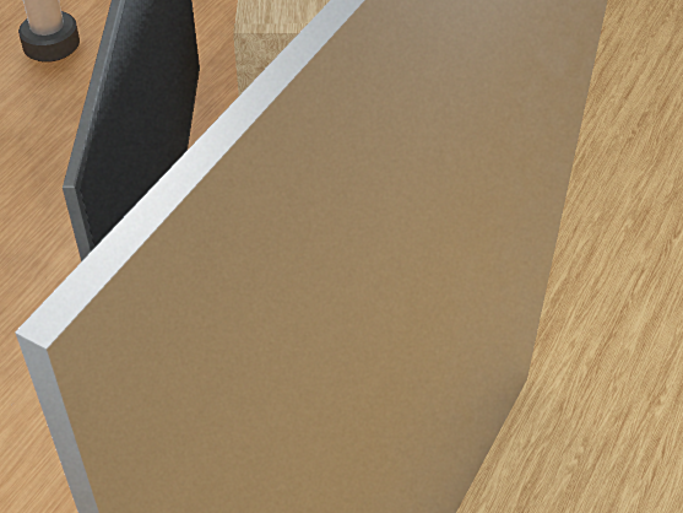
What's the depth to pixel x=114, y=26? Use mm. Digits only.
765
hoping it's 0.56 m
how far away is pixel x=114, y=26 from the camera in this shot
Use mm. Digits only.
765
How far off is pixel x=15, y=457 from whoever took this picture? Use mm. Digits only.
1011
